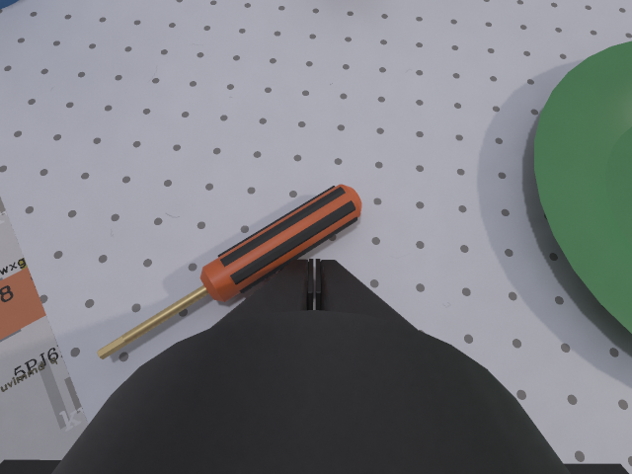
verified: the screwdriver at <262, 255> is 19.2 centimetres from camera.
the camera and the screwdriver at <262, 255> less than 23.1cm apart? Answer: Yes.
